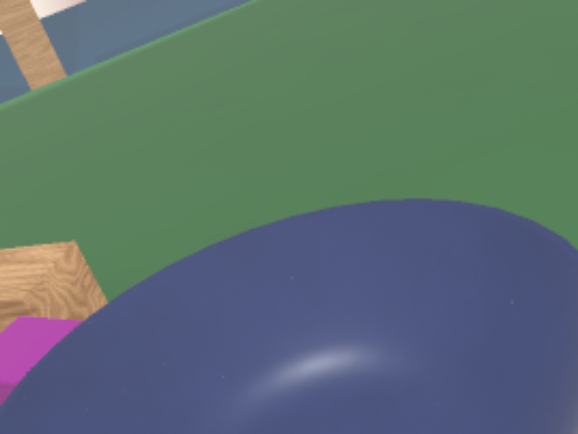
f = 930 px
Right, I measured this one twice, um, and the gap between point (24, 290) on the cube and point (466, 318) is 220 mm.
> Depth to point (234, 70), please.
about 836 mm
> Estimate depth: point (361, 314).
about 401 mm
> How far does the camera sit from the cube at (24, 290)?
about 463 mm
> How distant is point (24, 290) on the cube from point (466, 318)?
220 mm
